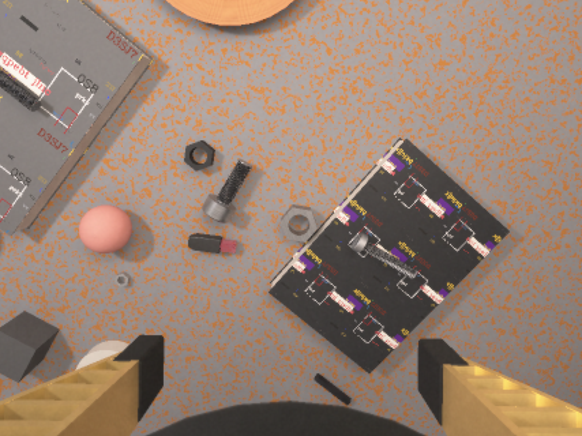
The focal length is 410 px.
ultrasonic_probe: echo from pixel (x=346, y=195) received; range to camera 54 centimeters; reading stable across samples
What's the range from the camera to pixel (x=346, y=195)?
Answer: 54 centimeters
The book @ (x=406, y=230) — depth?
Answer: 51.5 centimeters
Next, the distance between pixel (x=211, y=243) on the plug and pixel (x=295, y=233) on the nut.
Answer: 10.9 centimeters
